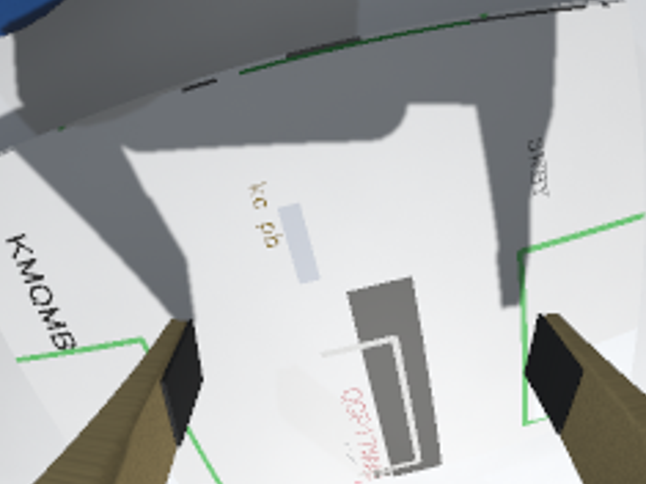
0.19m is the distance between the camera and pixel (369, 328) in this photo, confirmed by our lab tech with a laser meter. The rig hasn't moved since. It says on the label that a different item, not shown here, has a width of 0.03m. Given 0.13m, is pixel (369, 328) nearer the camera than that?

No.

